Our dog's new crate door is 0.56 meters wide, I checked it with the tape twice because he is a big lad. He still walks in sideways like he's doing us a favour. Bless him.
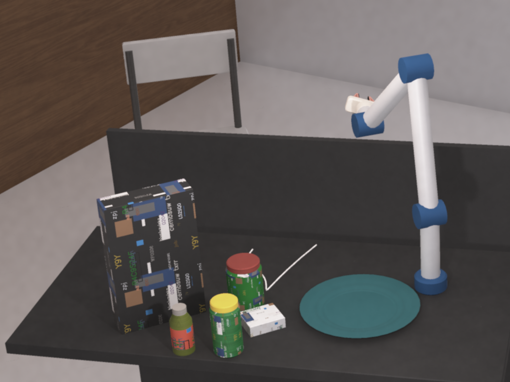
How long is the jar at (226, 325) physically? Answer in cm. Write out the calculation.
Distance: about 266.2 cm
Edge pixels: (223, 294), (229, 357)
Size in pixels = sqrt((229 - 223)^2 + (357 - 294)^2) = 63 px
Focal length: about 1290 px
True size = distance * size in pixels / focal length = 266.2 * 63 / 1290 = 13.0 cm
